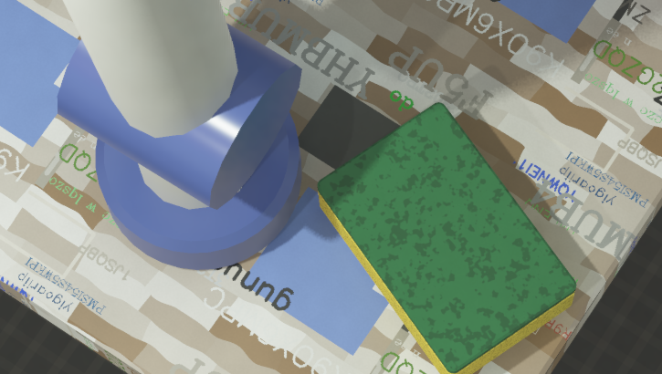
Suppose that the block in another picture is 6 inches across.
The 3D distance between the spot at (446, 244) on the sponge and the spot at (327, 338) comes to 2.6 inches.
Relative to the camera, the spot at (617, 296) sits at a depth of 67.9 inches.
